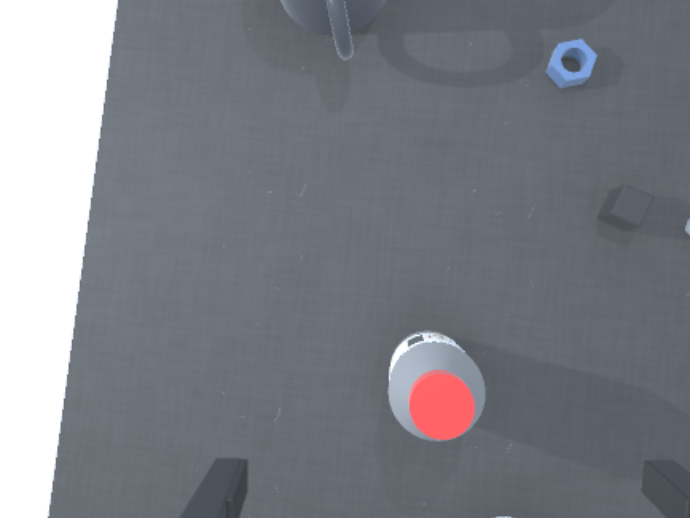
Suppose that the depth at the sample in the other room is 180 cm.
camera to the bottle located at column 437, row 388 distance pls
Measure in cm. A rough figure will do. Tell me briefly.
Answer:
Roughly 25 cm from the viewpoint.
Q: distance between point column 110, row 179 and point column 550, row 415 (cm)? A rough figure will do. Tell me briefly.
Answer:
Straight line: 34 cm.
